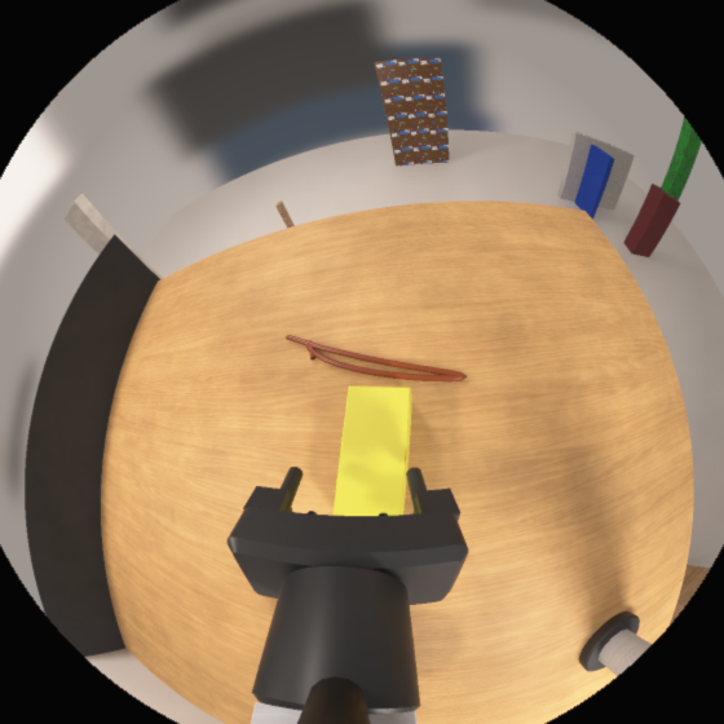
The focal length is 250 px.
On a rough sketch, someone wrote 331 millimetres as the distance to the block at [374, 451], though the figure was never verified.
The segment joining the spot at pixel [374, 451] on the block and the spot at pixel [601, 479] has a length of 252 millimetres.
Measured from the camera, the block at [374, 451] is 192 millimetres away.
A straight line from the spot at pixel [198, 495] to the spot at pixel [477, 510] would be 328 millimetres long.
